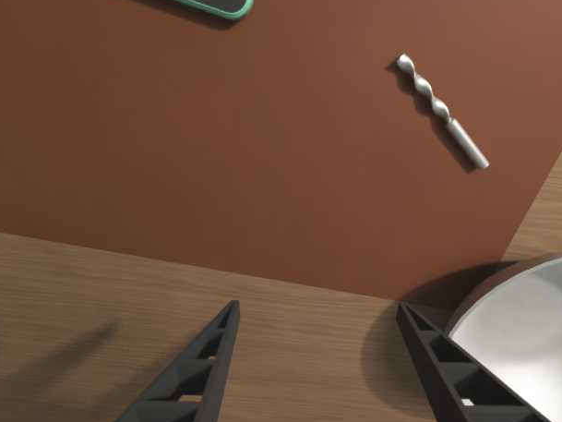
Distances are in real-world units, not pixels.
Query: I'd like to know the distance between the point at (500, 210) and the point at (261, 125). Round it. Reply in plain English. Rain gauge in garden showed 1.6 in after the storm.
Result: A string stretched from the point at (500, 210) to the point at (261, 125) would measure 7 in.
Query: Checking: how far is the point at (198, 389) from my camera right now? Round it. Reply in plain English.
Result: Relative to the camera, the point at (198, 389) sits at a depth of 4 in.
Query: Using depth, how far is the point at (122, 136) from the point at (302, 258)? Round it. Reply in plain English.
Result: The direct distance between the point at (122, 136) and the point at (302, 258) works out to 6 in.
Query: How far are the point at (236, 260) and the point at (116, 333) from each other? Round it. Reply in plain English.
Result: Taking depth into account, the point at (236, 260) and the point at (116, 333) are 5 in apart.
